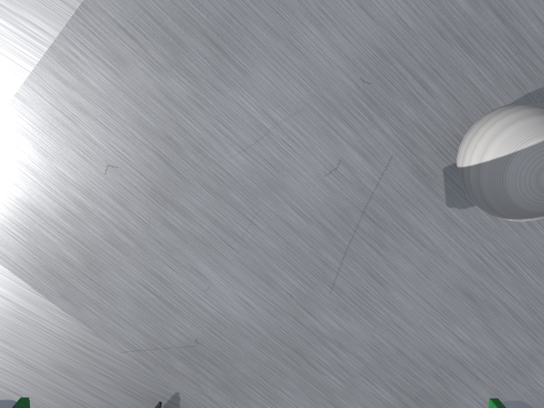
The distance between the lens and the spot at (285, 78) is 18 centimeters.
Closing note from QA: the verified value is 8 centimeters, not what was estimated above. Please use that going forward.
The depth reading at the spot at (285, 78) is 8 centimeters.
